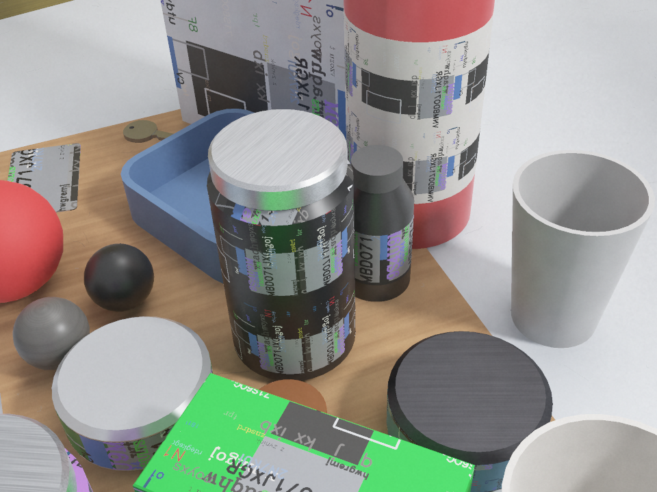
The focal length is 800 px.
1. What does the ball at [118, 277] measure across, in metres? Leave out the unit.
0.041
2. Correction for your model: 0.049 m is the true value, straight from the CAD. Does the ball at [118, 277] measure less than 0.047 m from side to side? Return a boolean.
false
